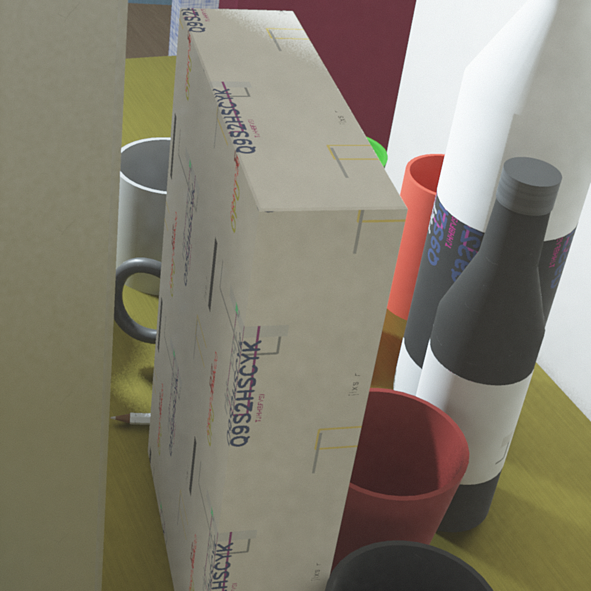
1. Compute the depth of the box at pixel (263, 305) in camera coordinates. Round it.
Relative to the camera, the box at pixel (263, 305) sits at a depth of 43 centimeters.
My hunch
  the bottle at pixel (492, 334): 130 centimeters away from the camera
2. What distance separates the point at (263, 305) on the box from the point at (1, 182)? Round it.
In the real scene, the point at (263, 305) on the box and the point at (1, 182) are separated by 11 centimeters, point to point.
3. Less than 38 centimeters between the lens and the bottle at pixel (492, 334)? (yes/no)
No
